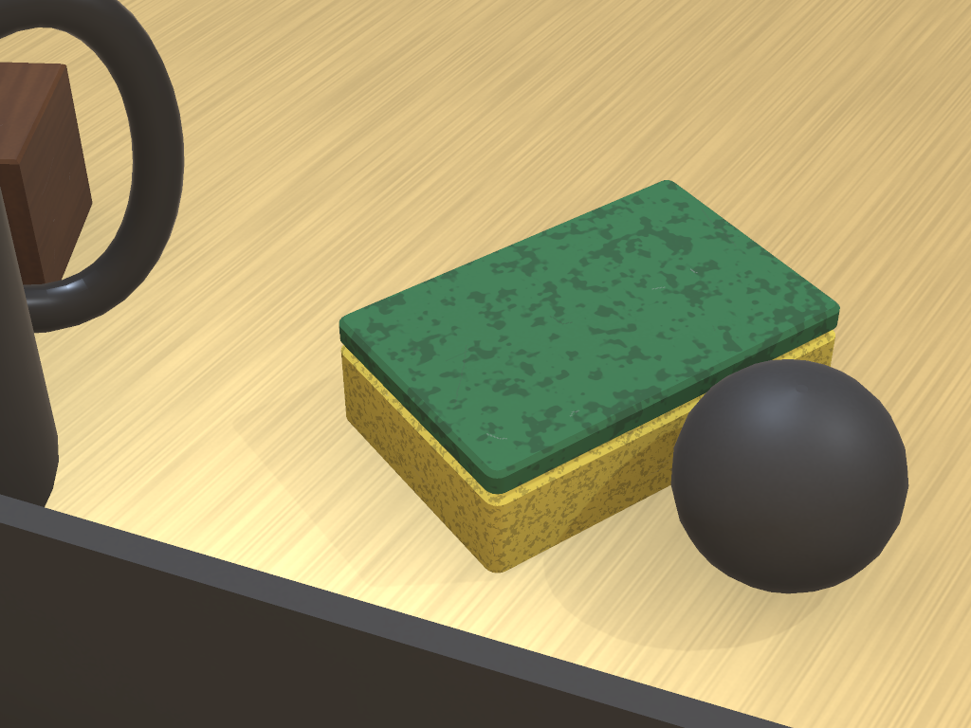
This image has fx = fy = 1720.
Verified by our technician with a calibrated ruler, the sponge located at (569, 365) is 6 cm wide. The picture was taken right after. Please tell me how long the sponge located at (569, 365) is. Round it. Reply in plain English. 9 cm end to end.
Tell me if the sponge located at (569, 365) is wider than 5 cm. yes
